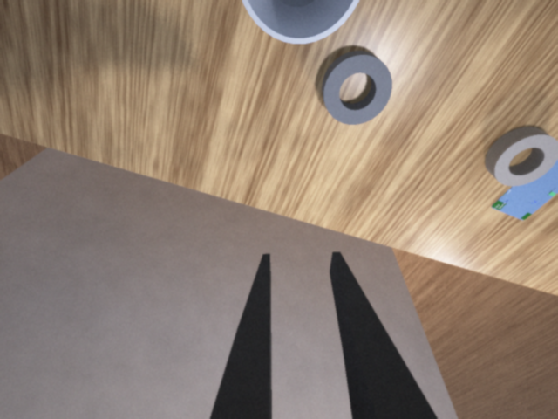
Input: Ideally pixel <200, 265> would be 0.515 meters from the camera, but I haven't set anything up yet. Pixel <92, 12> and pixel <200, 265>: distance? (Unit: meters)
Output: 0.54 meters
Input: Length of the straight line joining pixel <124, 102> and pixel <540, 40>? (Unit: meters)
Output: 0.379 meters
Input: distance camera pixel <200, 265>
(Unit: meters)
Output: 0.7 meters
